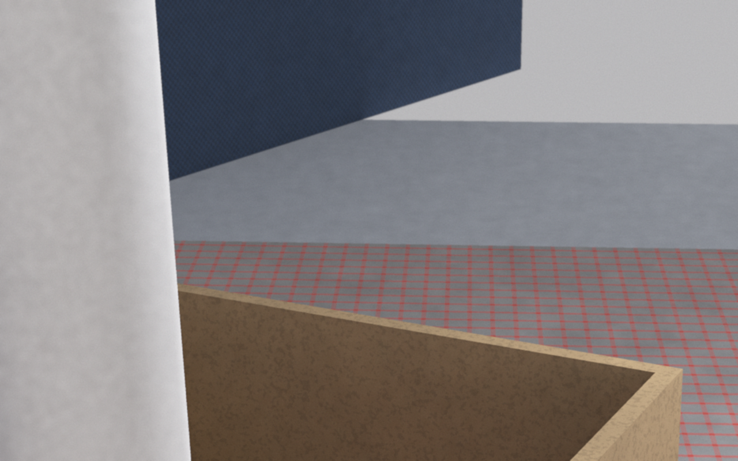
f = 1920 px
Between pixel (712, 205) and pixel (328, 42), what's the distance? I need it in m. 1.244
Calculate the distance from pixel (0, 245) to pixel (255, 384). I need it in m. 0.544
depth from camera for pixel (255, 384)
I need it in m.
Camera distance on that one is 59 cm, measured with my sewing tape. 0.59
